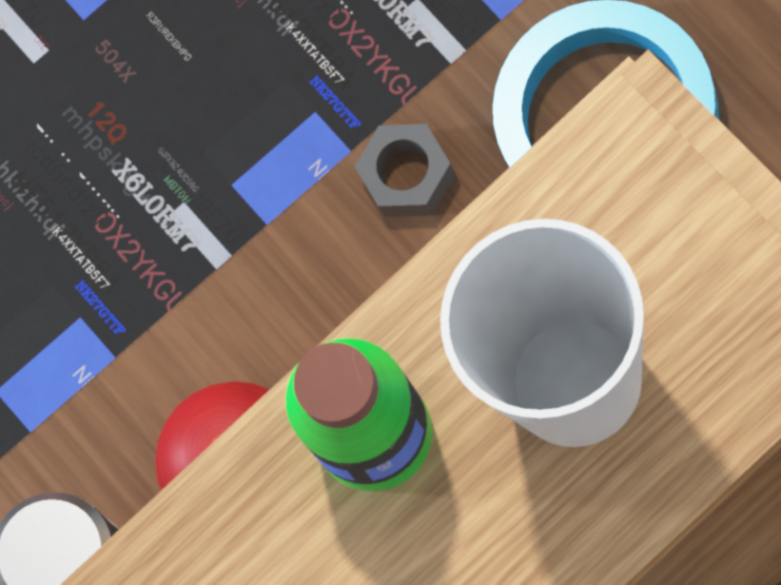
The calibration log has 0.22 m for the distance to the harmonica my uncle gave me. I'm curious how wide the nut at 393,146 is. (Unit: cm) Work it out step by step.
Distance ≈ 191.4 cm
Endpoints: (370, 191), (440, 149)
Size in pixels = √((440 - 370)² + (191 - 149)²) = 82 px
Focal length ≈ 4170 px
True size = distance · size in pixels / focal length = 191.4 · 82 / 4170 = 3.8 cm
